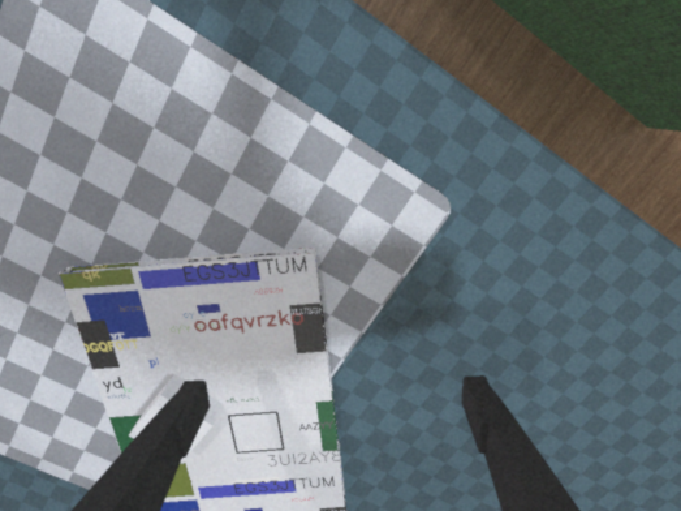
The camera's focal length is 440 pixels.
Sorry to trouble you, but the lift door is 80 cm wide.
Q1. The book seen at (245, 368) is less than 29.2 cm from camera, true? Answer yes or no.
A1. Yes

